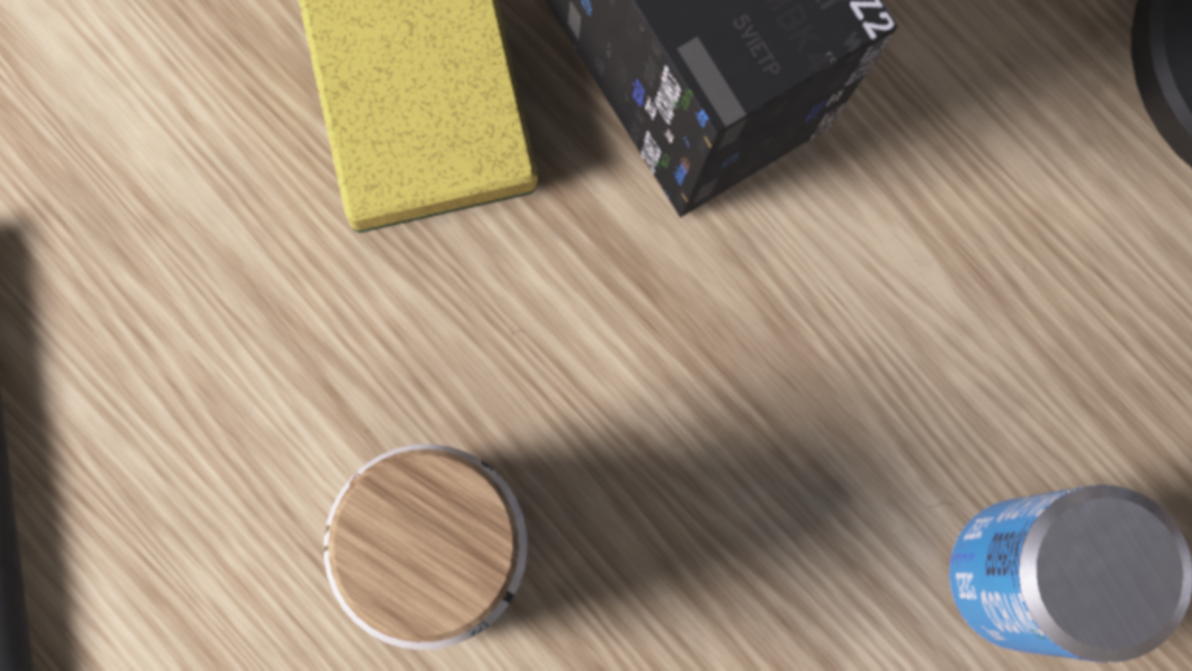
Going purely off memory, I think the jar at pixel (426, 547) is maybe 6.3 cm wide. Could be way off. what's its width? 6.1 cm.
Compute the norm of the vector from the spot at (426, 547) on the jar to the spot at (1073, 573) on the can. 19.5 cm.
